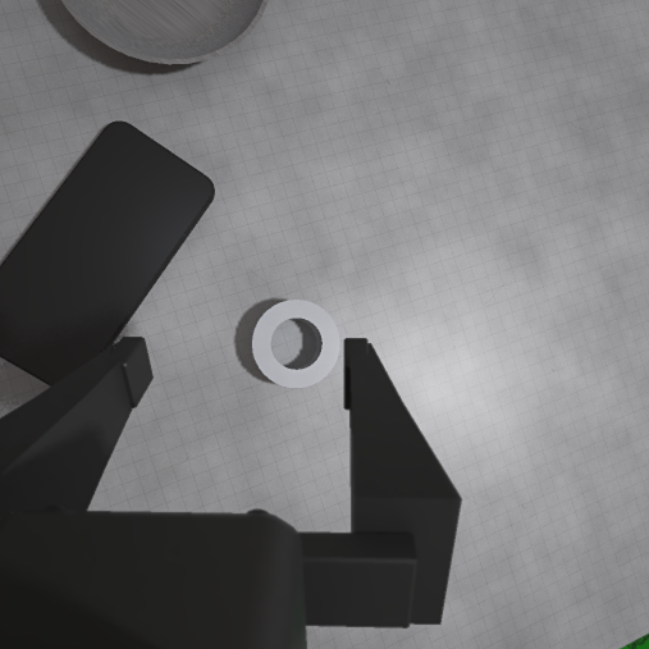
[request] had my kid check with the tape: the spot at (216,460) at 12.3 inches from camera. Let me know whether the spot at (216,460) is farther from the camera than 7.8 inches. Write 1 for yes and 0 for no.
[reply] 1
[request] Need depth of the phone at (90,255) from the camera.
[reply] 11.6 inches
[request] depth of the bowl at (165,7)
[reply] 12.4 inches
